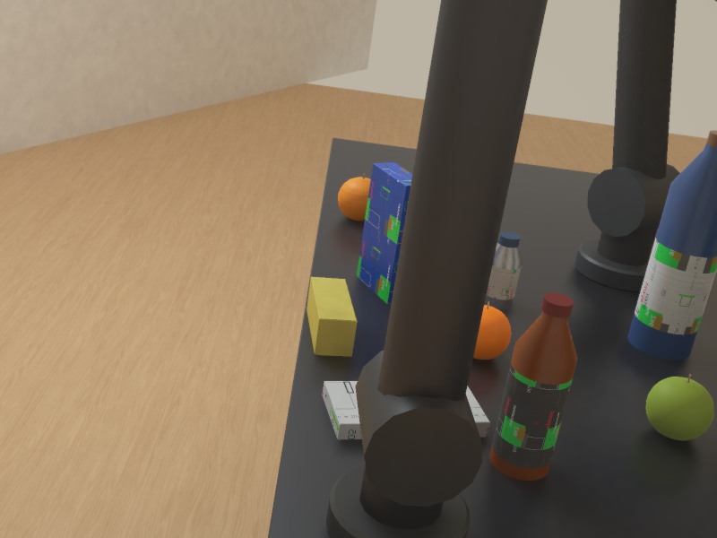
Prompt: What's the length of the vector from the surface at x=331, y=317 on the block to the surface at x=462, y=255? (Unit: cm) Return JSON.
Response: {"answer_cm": 44.9}

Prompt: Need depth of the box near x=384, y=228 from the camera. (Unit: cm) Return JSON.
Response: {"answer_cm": 131.3}

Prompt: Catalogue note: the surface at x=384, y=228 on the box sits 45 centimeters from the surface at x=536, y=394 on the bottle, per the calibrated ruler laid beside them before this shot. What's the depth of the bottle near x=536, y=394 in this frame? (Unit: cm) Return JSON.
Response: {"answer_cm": 93.8}

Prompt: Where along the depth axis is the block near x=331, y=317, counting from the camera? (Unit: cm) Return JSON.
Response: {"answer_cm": 115.2}

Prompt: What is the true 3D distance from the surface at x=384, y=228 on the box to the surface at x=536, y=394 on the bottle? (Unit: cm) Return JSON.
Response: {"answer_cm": 45}

